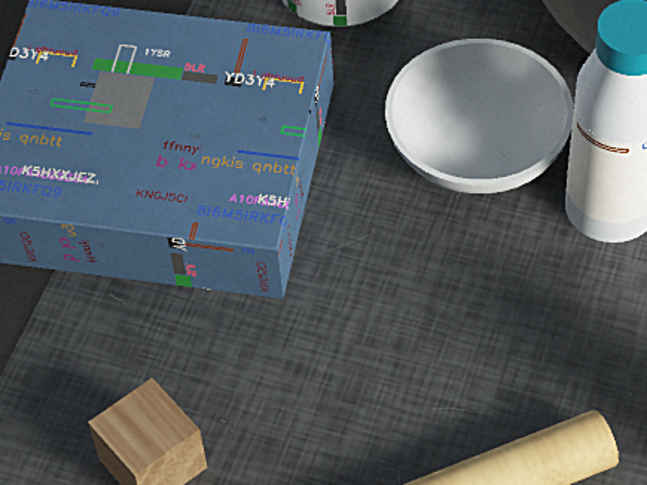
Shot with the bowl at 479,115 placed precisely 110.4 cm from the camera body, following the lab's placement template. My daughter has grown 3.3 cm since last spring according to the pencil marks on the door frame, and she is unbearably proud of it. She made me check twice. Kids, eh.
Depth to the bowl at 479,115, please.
110.4 cm
